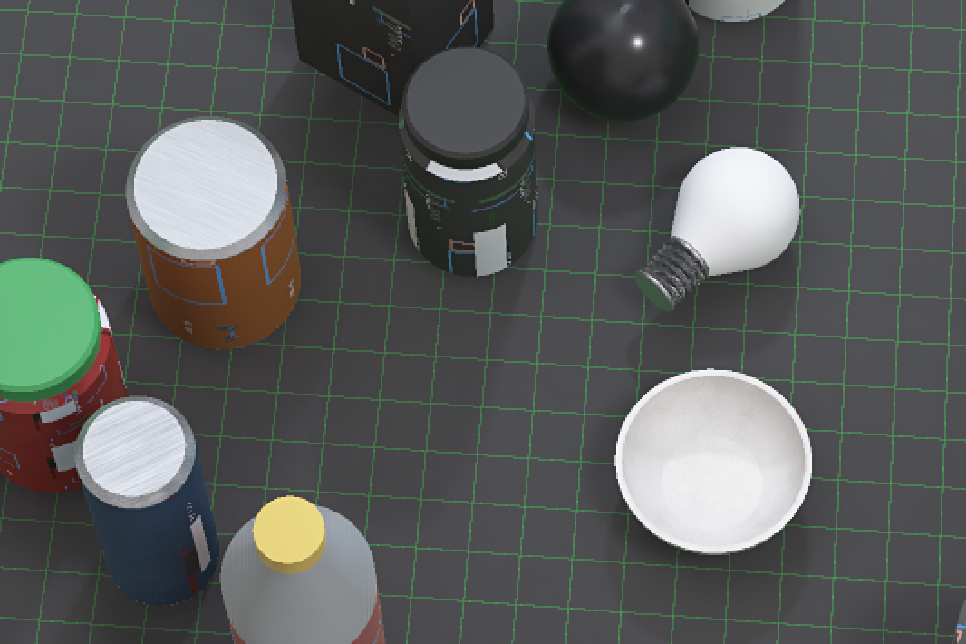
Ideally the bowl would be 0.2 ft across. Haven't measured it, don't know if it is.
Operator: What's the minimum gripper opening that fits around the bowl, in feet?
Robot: 0.3
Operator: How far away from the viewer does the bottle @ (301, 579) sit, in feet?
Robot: 5.6
